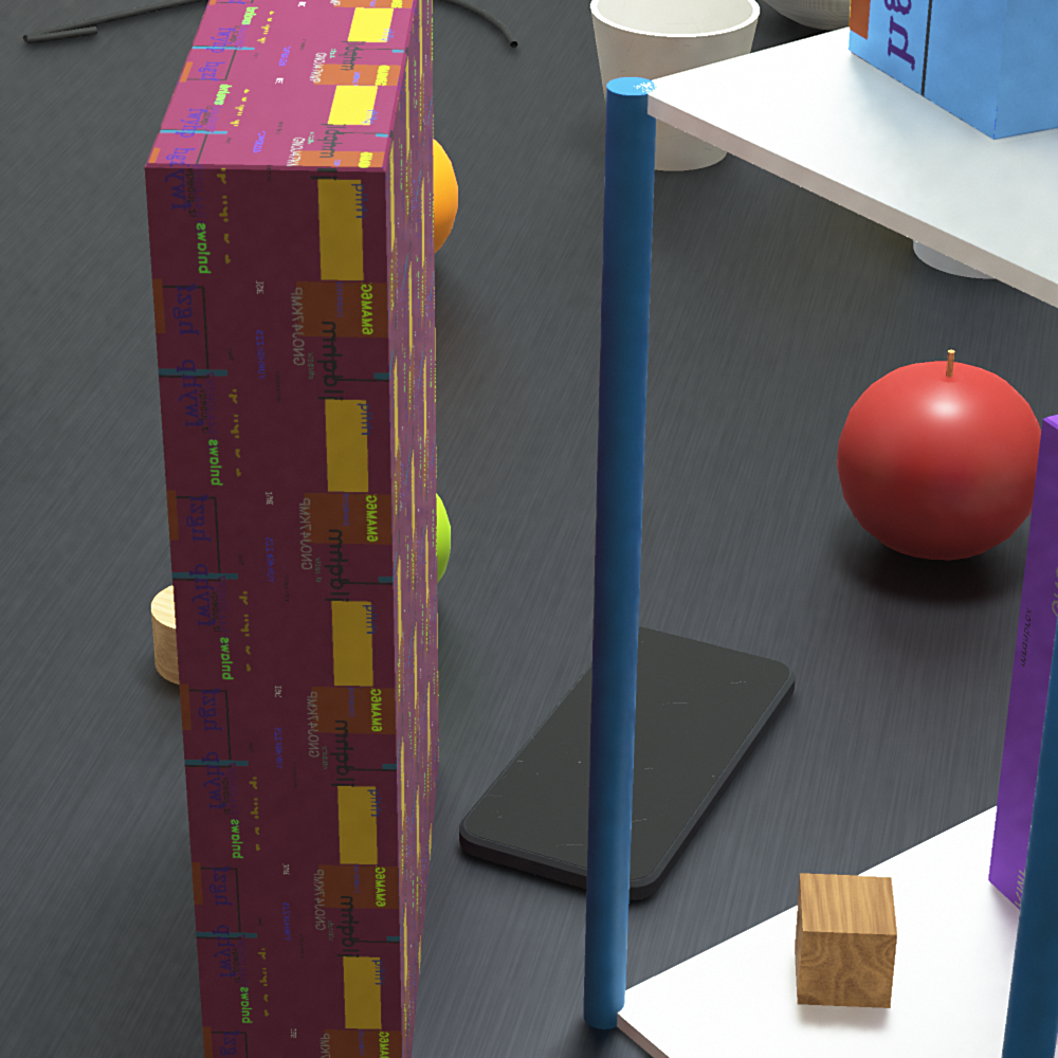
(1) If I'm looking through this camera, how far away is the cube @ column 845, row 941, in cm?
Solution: 78.7cm
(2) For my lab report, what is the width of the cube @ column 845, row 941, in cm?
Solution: 3cm
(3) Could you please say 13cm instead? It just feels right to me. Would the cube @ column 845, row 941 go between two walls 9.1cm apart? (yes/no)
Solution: yes
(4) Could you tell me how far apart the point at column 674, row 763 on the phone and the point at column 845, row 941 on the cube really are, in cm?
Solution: 13cm
